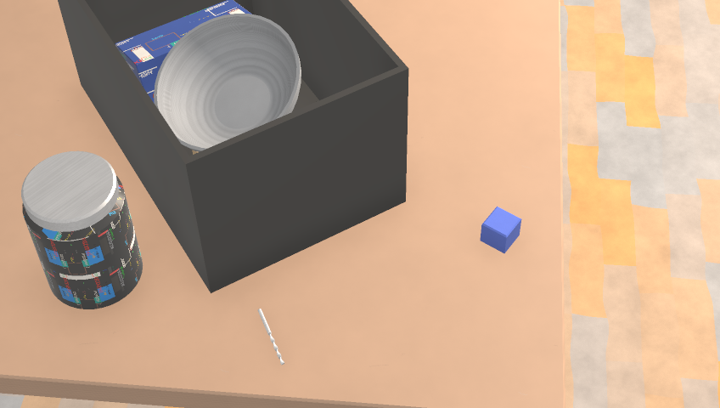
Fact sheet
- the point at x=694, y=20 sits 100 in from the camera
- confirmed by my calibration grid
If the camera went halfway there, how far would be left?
50 in

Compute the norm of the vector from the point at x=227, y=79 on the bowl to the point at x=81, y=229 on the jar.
9 in

